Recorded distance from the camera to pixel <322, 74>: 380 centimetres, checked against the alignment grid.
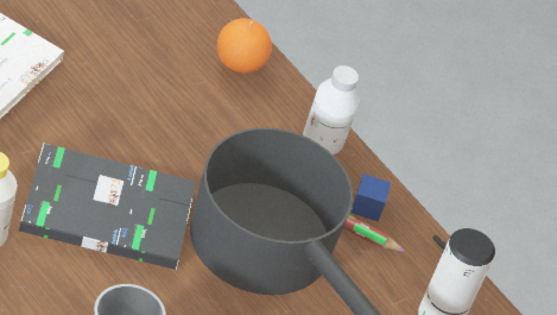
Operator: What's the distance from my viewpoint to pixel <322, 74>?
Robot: 380 centimetres
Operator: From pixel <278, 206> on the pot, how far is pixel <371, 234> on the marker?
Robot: 11 centimetres
